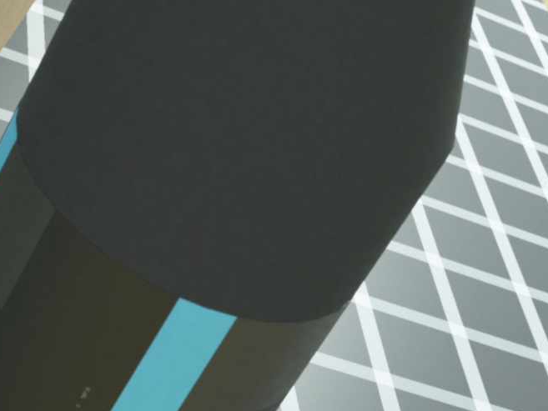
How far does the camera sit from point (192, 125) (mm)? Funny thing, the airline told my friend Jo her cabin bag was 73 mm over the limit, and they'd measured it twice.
283 mm.
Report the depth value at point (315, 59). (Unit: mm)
280 mm.
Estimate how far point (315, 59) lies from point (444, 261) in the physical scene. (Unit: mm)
404 mm.
